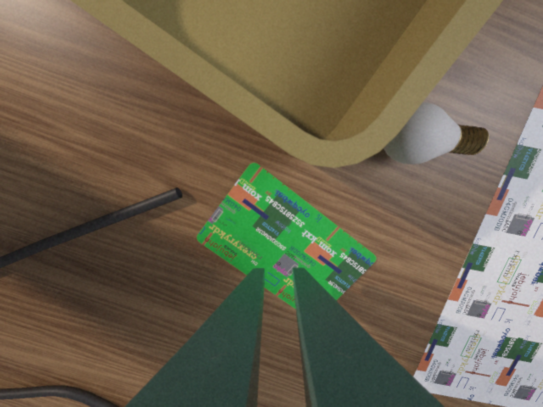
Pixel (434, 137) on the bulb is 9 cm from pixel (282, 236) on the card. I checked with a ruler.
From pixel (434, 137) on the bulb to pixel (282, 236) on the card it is 9 cm.
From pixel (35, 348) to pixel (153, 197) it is 16 cm.
